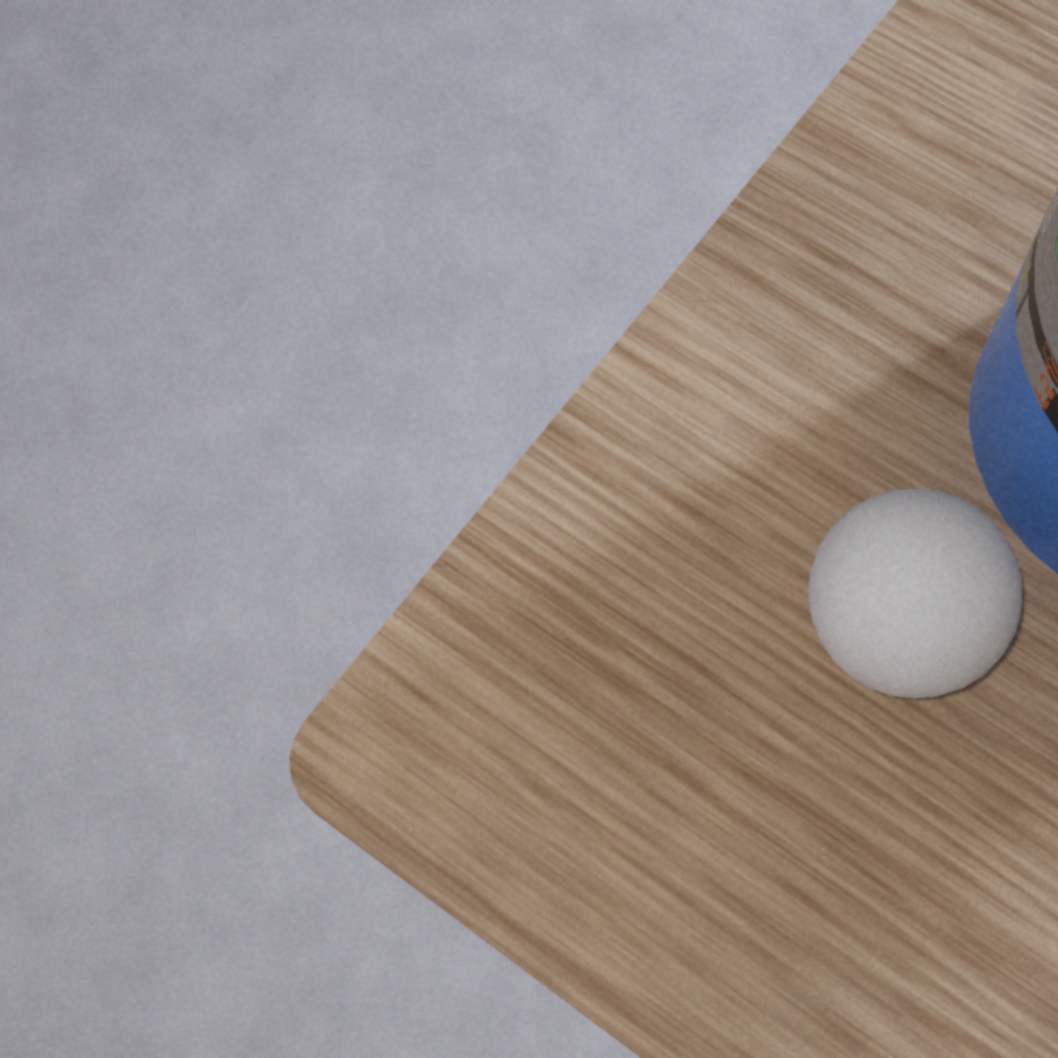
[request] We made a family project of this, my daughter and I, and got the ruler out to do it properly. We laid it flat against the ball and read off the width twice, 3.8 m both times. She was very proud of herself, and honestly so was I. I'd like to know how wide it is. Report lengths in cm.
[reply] About 3.8 centimeters, going by the photo. Is 3.8 m a typo?
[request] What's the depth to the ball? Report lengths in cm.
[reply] About 30.1 centimeters
